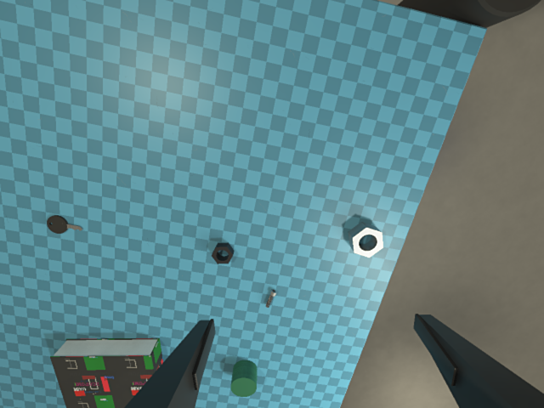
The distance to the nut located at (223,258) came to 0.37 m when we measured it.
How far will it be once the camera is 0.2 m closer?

0.17 m

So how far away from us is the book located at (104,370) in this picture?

0.395 m

